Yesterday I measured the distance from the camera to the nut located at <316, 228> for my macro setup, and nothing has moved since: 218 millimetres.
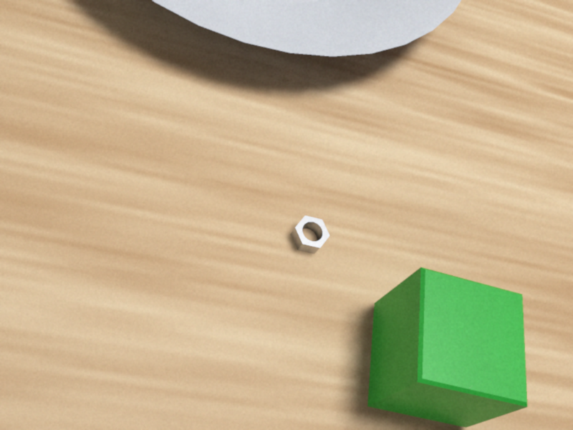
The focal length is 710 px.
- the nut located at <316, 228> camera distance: 218 millimetres
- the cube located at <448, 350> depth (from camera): 180 millimetres
